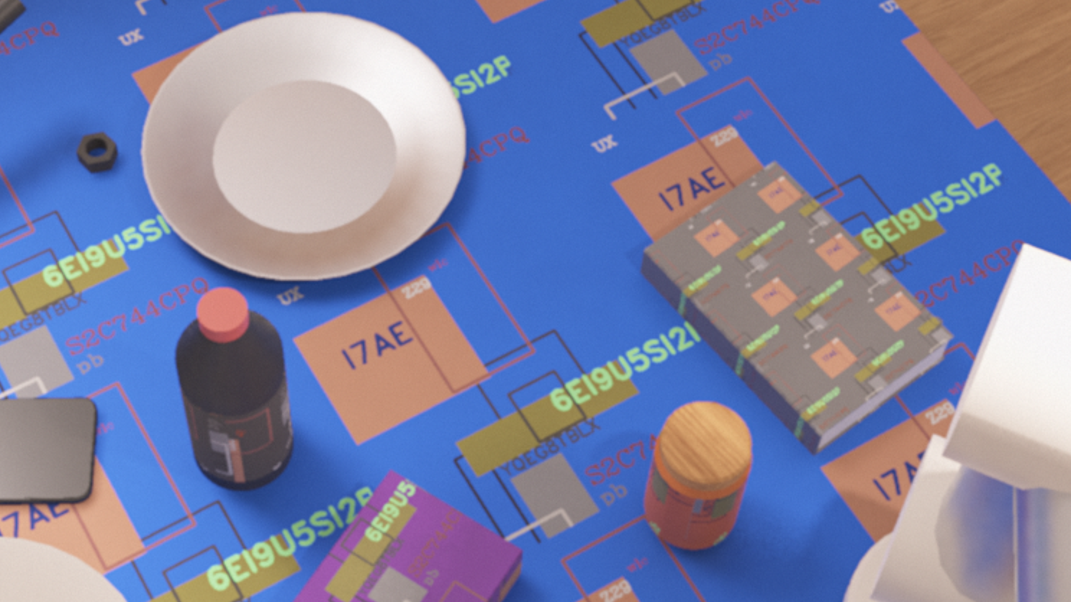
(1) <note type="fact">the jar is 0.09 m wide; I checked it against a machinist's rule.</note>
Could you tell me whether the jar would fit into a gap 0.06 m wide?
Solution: No.
